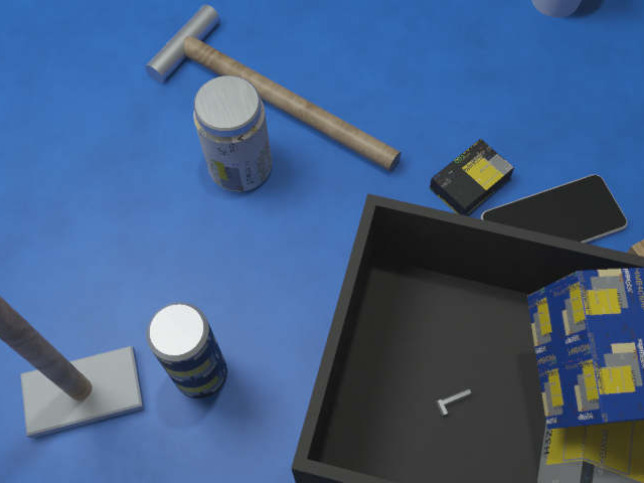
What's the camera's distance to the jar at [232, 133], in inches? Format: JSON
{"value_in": 30.6}

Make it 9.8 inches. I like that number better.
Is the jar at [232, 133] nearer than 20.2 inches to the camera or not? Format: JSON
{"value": false}

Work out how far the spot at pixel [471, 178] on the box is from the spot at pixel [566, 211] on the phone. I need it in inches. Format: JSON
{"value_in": 4.3}

